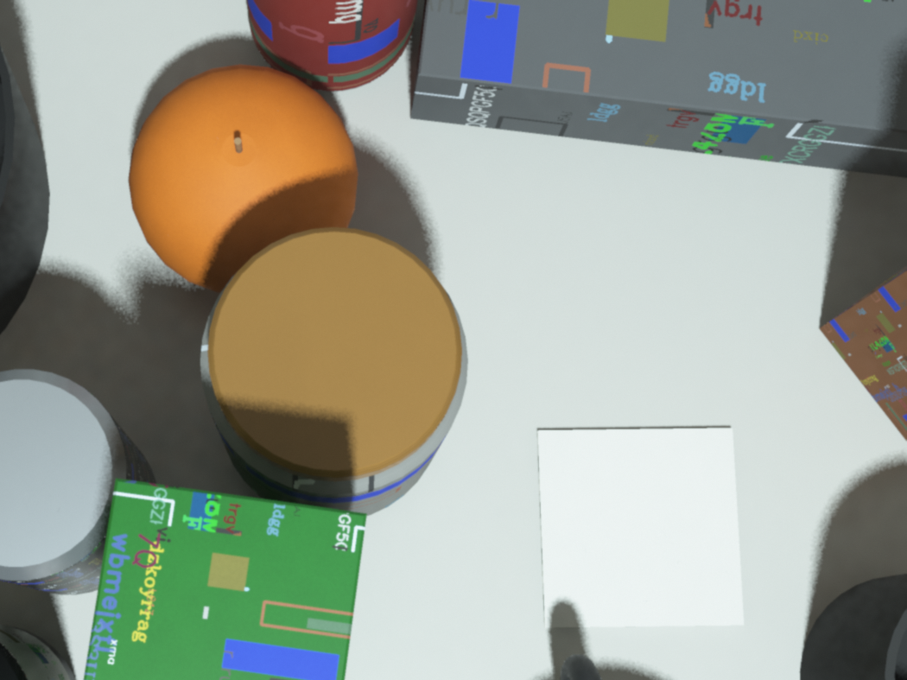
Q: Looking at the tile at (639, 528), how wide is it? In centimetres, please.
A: 7.4 centimeters
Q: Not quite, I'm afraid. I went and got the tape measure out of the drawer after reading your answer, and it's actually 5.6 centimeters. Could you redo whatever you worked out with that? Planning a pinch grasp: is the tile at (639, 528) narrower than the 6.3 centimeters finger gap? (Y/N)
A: Y
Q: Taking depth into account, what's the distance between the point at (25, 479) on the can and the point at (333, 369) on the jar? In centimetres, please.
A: 7.7 centimeters
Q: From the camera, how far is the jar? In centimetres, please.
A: 39.8 centimeters
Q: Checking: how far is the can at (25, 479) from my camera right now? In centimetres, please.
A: 40.2 centimeters
